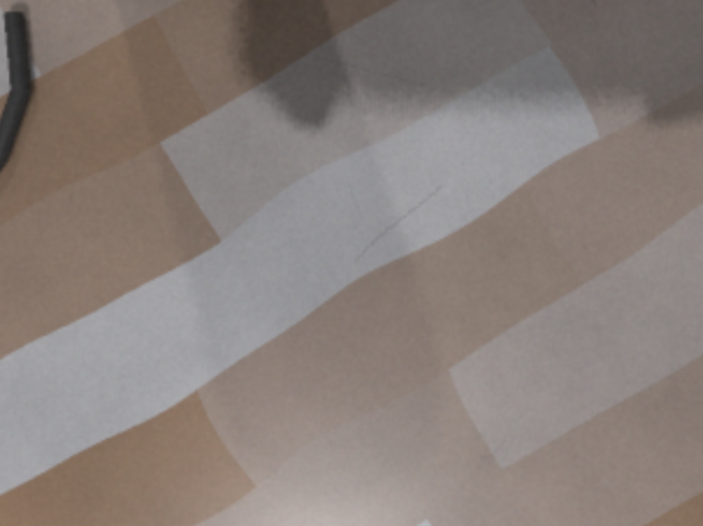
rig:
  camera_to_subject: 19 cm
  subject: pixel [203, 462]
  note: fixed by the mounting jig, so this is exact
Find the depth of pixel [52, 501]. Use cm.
19 cm
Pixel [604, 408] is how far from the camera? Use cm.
18 cm
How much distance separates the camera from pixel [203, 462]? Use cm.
19 cm
